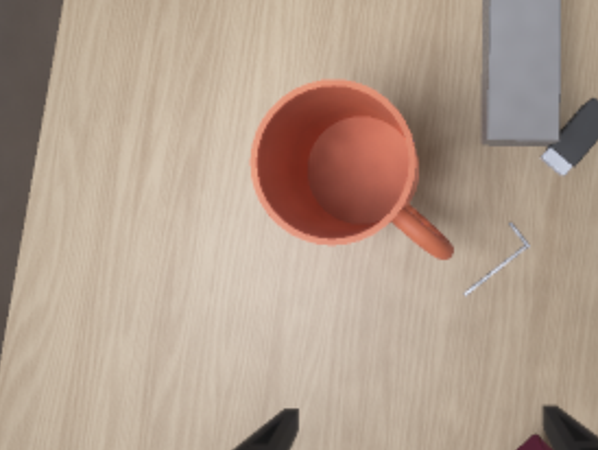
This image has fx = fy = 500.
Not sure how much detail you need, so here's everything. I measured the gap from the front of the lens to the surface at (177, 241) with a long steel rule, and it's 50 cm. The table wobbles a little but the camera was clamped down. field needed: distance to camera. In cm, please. 50 cm
